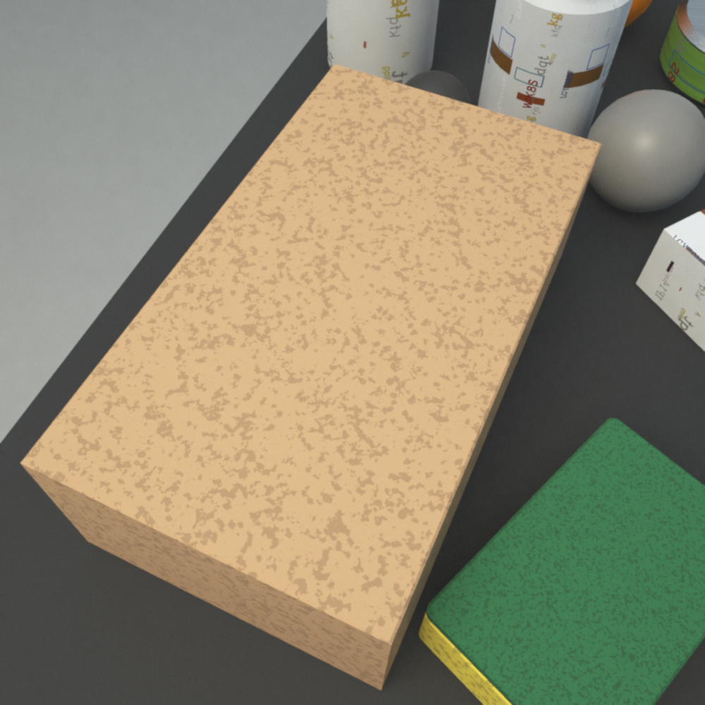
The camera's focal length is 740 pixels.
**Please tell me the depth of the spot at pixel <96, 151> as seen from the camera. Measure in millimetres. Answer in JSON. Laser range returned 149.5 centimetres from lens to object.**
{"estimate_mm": 1495}

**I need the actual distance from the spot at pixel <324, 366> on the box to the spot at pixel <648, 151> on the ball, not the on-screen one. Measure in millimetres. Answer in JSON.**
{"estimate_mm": 174}

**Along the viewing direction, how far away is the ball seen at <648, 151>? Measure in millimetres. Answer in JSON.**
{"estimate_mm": 297}

